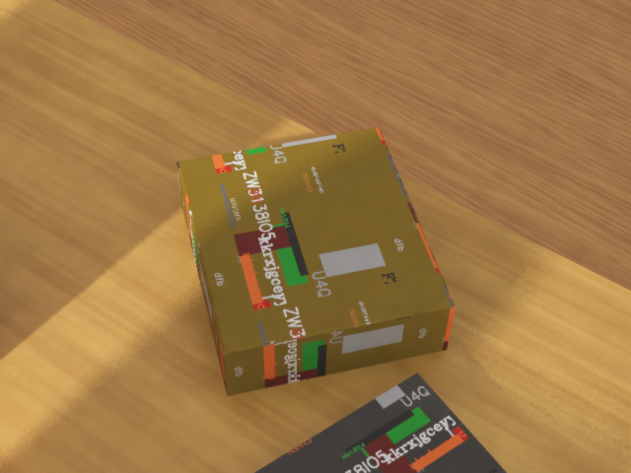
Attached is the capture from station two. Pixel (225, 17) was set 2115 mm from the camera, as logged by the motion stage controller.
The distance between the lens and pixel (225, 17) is 2115 mm.
